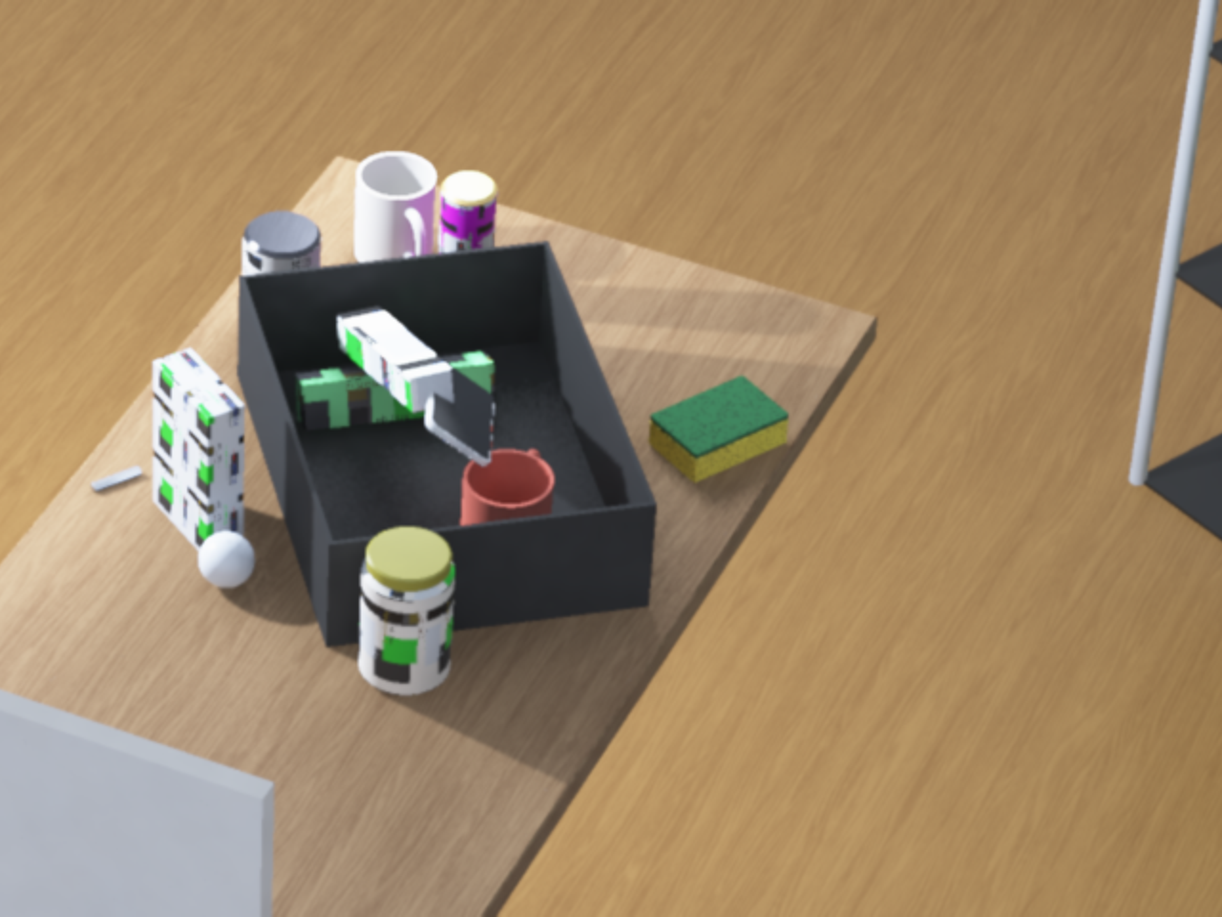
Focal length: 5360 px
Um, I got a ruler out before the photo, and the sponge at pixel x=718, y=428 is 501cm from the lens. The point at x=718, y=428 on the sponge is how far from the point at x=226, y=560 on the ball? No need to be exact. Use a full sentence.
The distance from the point at x=226, y=560 on the ball to the point at x=718, y=428 on the sponge is 50cm.
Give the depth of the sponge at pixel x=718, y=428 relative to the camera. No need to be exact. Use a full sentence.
The camera sees the sponge at pixel x=718, y=428 at a depth of 501cm.
